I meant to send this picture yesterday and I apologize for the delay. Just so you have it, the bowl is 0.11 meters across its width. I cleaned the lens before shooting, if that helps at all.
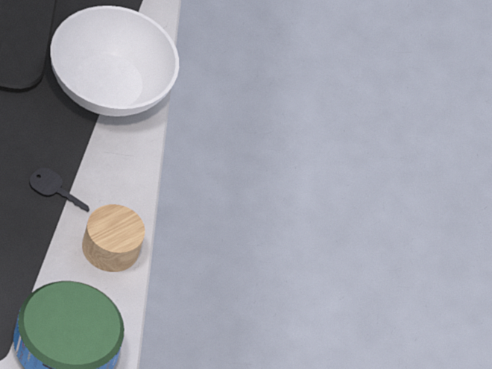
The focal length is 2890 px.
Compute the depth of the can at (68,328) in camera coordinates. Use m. 2.3
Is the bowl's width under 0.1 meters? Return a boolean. false
